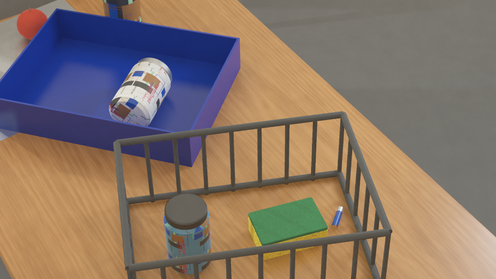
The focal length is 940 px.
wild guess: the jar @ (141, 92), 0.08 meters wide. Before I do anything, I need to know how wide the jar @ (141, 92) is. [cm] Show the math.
Distance ≈ 175.0 cm
Opposite edges: (123, 82), (161, 103)
Span in the image = √((161 − 123)² + (103 − 82)²) = 43 px
Real span = distance × span in the image / focal length = 175.0 × 43 / 940 = 8.0 cm
